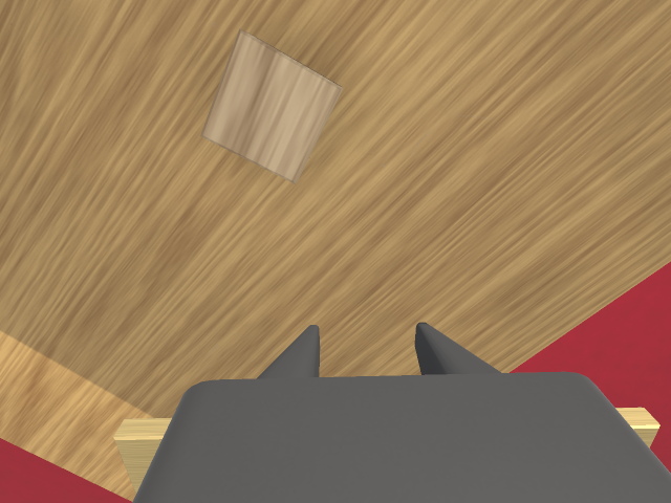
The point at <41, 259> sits 24 cm from the camera.
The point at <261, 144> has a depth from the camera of 16 cm.
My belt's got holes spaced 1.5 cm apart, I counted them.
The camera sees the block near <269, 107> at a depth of 16 cm.
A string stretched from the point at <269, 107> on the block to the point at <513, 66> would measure 13 cm.
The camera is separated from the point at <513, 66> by 19 cm.
